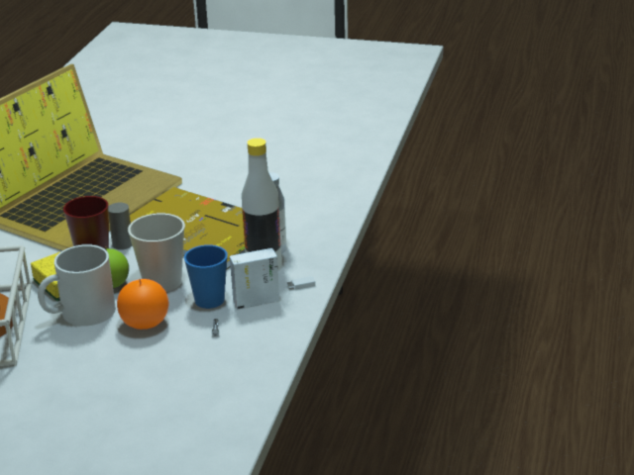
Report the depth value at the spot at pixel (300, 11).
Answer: about 3.43 m
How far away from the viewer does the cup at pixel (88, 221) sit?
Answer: about 2.04 m
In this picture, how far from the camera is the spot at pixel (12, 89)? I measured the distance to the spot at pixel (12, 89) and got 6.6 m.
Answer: 6.6 m
